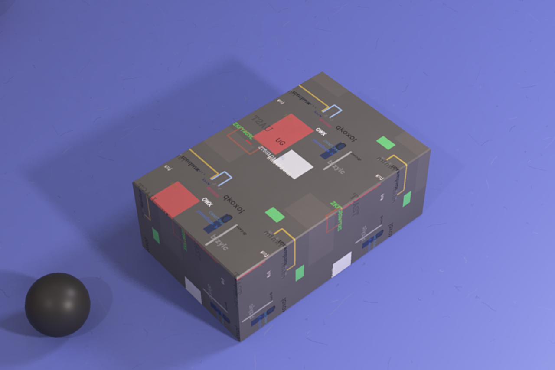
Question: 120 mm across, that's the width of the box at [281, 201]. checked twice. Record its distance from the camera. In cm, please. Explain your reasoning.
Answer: Physical span ~ 12.0 cm (your figure)
Opposite edges: (233, 123), (339, 272)
Span in the image = sqrt((339 - 233)**2 + (272 - 123)**2) = 183 px
Focal length ~ 1040 px
Depth = focal length * physical span / span in the image = 1040 * 12.0 / 183 = 68.2 cm
